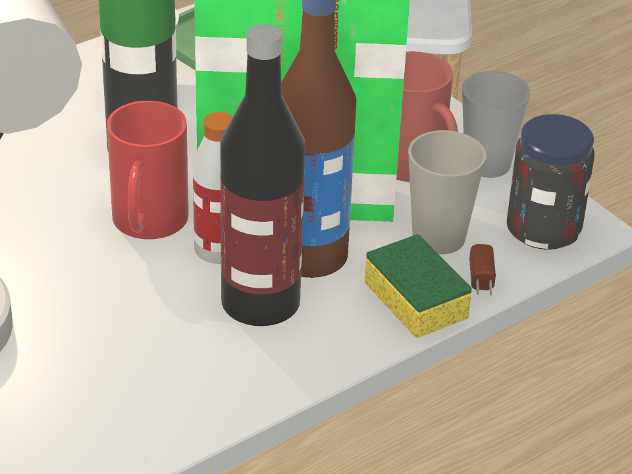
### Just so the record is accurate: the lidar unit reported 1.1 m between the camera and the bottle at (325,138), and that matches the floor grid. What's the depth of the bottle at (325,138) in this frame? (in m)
1.1 m

